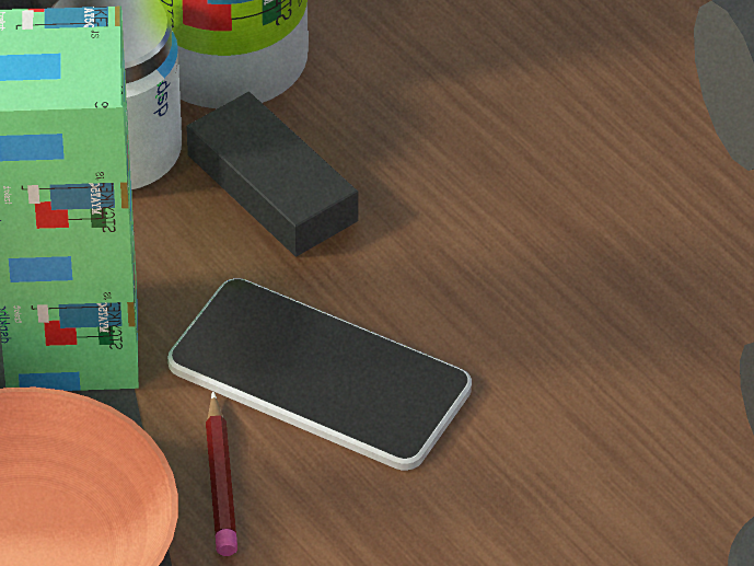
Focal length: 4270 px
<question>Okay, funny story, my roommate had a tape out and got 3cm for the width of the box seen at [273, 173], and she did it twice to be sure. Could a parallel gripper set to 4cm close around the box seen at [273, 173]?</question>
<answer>Yes</answer>
